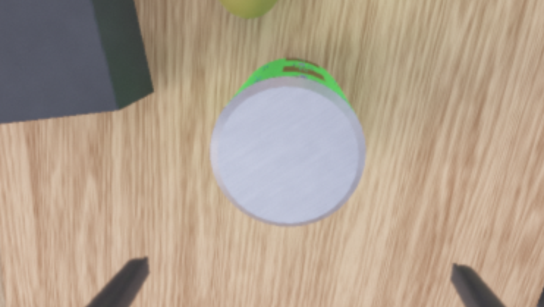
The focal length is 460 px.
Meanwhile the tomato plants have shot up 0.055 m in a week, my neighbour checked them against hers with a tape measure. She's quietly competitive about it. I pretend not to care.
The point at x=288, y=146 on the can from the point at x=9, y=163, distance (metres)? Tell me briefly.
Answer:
Looks like 0.234 m.
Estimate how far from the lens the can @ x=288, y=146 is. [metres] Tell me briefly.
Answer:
Roughly 0.216 m from the viewpoint.
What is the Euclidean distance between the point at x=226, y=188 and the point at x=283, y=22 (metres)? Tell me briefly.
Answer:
Approximately 0.134 m.
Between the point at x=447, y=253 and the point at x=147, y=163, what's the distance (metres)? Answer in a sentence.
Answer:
That's roughly 0.235 m.
